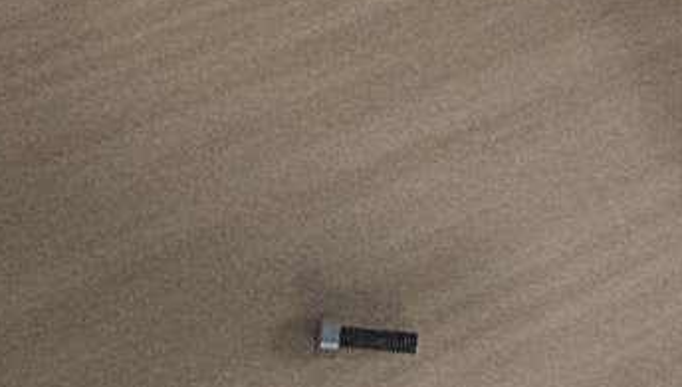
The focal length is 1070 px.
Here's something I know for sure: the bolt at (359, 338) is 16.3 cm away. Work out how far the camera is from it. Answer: 16.3 cm.
